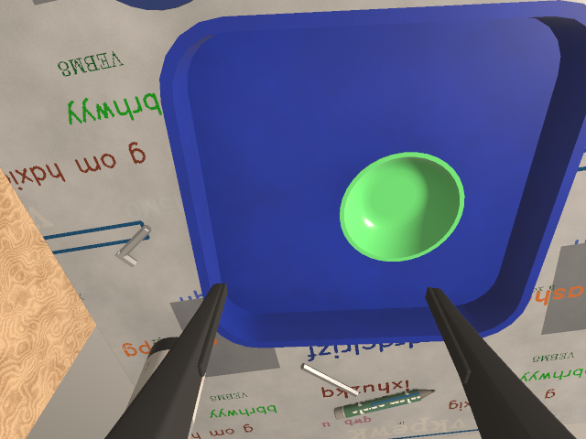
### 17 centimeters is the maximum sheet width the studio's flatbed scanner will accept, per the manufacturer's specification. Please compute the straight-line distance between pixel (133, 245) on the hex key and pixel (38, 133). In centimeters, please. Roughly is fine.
approximately 10 centimeters

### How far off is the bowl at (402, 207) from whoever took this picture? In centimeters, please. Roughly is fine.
approximately 26 centimeters

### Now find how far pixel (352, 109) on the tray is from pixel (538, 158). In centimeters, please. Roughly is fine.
approximately 13 centimeters

